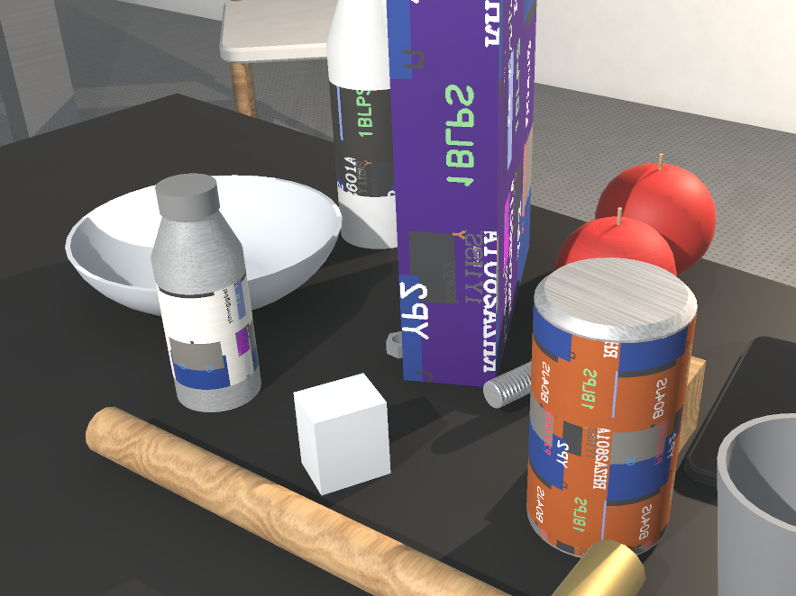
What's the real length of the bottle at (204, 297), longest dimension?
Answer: 5.1 in.
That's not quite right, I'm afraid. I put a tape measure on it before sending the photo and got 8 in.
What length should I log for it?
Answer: 8 in.
